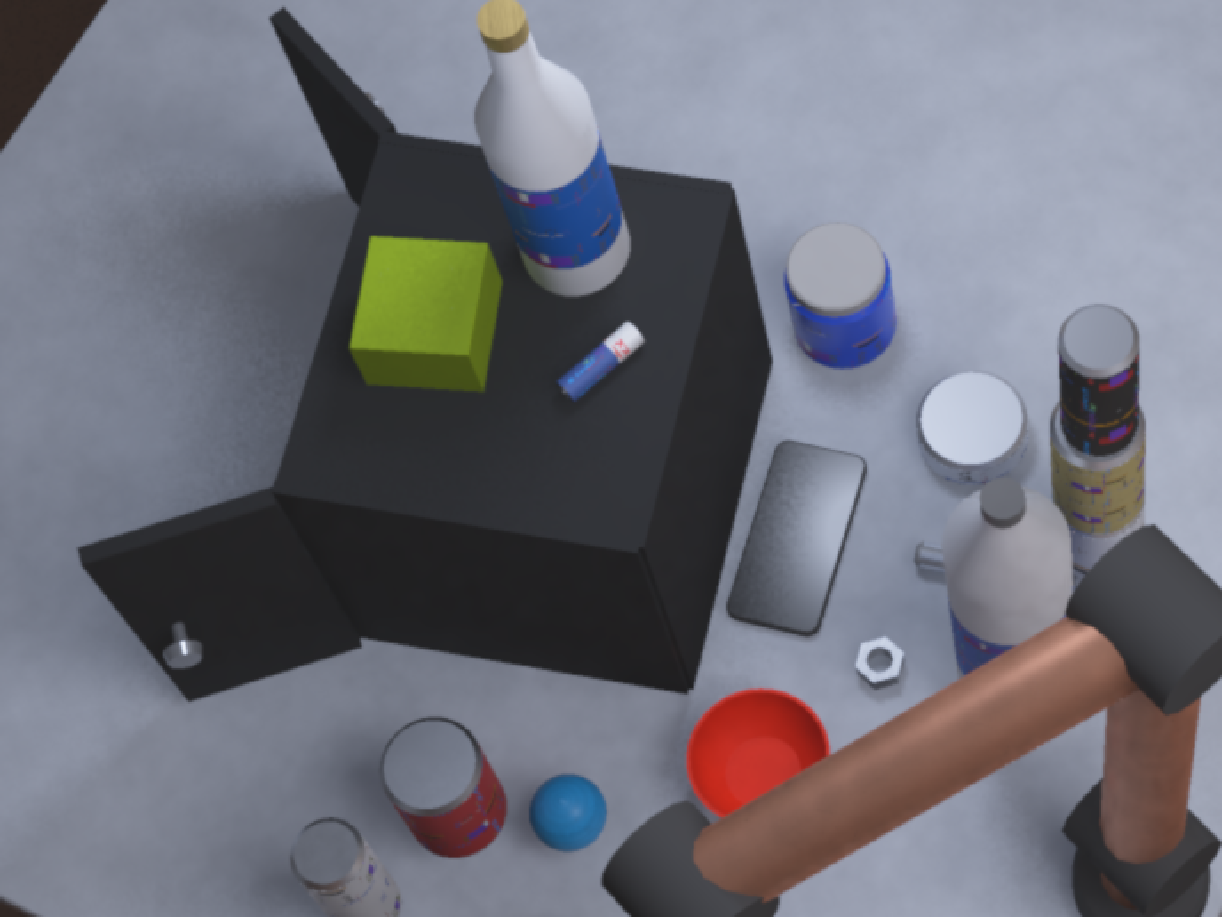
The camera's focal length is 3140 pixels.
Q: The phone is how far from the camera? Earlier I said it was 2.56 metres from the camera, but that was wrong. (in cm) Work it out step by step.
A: Real span ≈ 7.3 cm
Edges: (752, 524), (842, 551)
Apparent span = sqrt((842 - 752)^2 + (551 - 524)^2) = 94 px
Depth = focal length * real span / apparent span = 3140 * 7.3 / 94 = 243.9 cm
